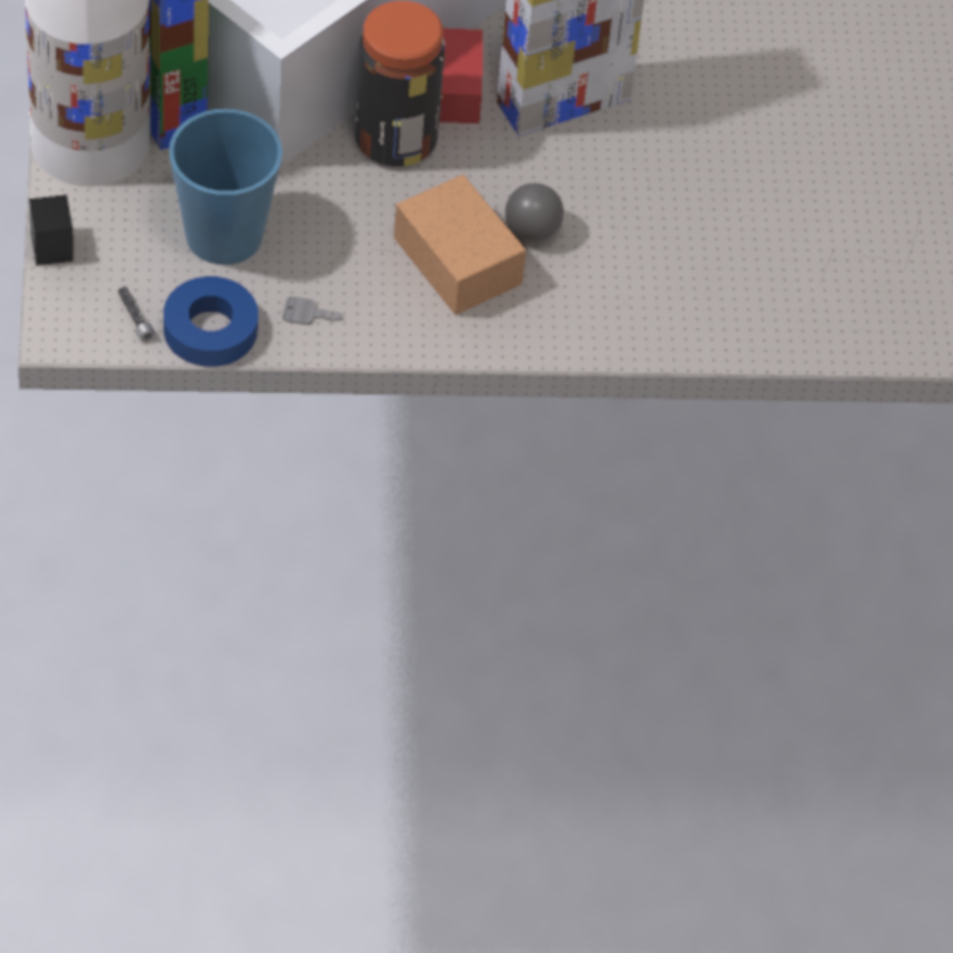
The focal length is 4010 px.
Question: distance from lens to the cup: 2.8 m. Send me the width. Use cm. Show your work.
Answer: Distance from the camera = 280.0 cm (given)
Edges: (176, 187), (275, 187)
Span in pixels = 275 - 176 = 99 px
Actual span = distance from the camera * span in pixels / focal length = 280.0 * 99 / 4010 = 6.9 cm
